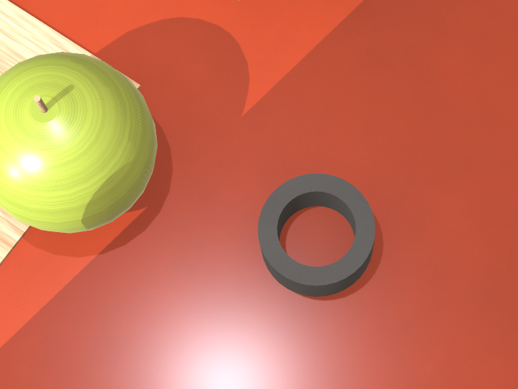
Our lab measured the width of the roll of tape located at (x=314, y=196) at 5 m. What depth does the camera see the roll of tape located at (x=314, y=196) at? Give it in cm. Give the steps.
5 m can't be right, so I'll go by the picture.
Actual size ≈ 4.7 cm
Endpoints: (258, 234), (374, 234)
Size in the image = 374 - 258 = 116 px
Focal length ≈ 1060 px
Depth = focal length × actual size / size in the image = 1060 × 4.7 / 116 = 42.9 cm
